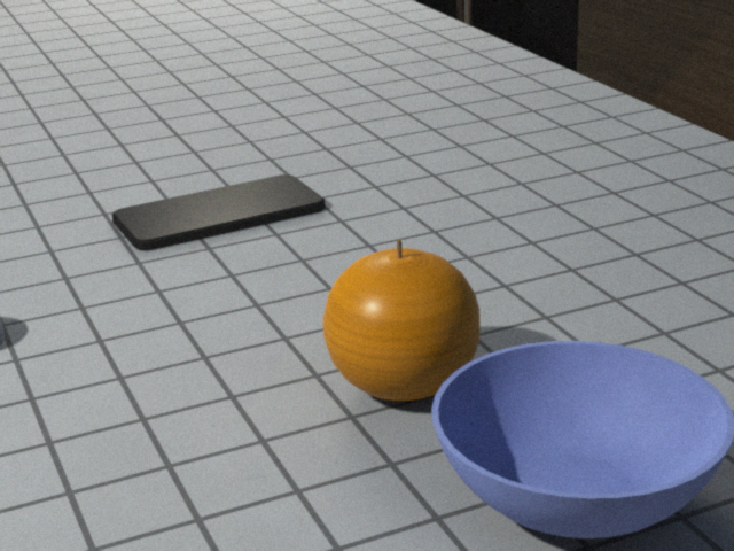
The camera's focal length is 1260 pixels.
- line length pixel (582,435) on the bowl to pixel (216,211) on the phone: 376 mm.
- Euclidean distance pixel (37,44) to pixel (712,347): 930 mm.
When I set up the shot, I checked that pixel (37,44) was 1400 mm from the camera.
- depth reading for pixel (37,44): 1400 mm.
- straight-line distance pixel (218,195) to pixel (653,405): 427 mm.
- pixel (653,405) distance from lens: 612 mm.
